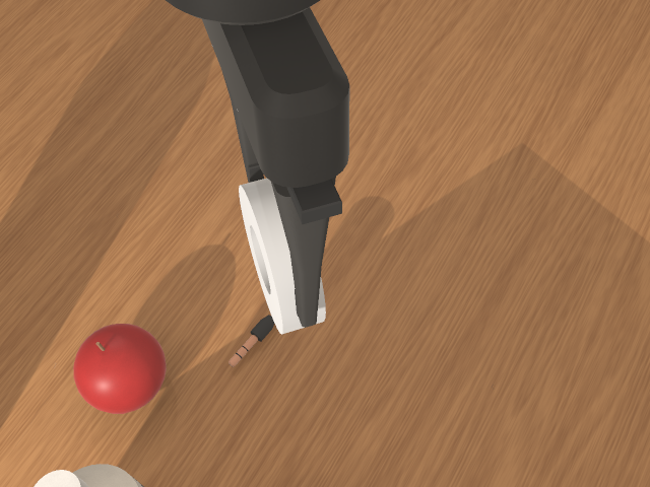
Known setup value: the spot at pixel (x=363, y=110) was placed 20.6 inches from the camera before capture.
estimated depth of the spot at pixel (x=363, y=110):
20.6 inches
